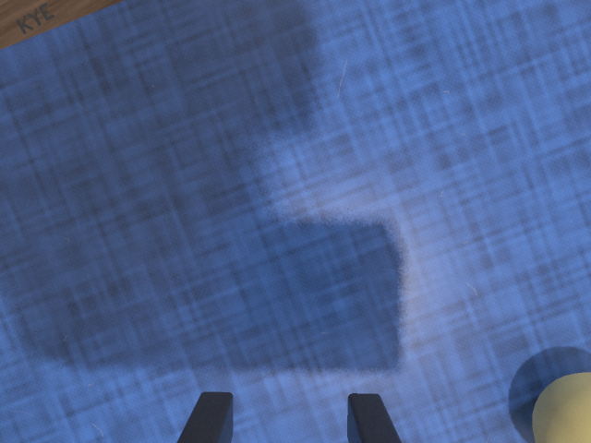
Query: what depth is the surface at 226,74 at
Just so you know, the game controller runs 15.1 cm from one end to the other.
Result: I'd say 15.7 cm.
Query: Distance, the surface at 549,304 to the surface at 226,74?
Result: Looks like 15.8 cm.
